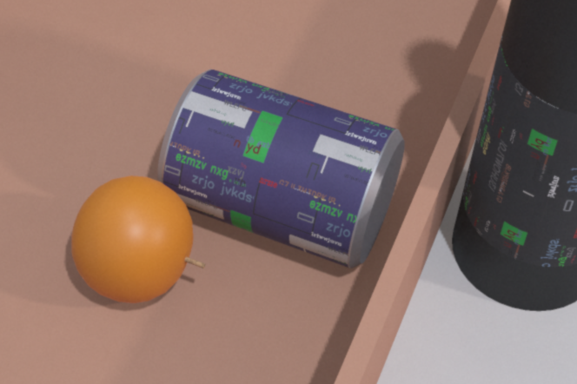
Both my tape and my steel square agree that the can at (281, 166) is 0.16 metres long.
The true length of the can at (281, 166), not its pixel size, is 0.16 metres.
